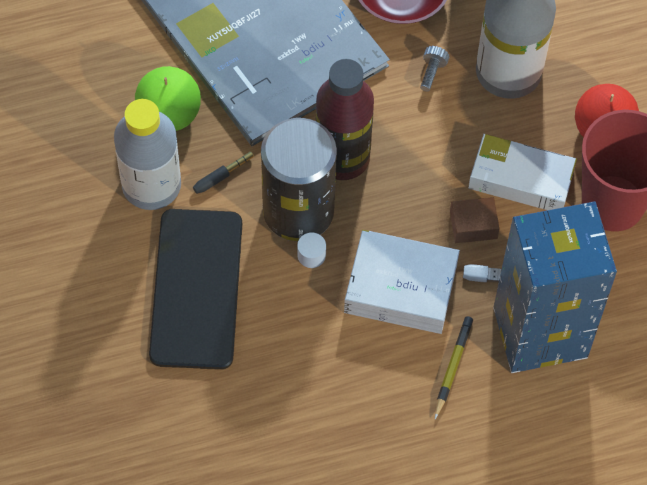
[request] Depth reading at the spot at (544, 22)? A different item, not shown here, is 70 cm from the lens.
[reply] Looks like 184 cm.
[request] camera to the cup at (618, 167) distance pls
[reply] Close to 189 cm.
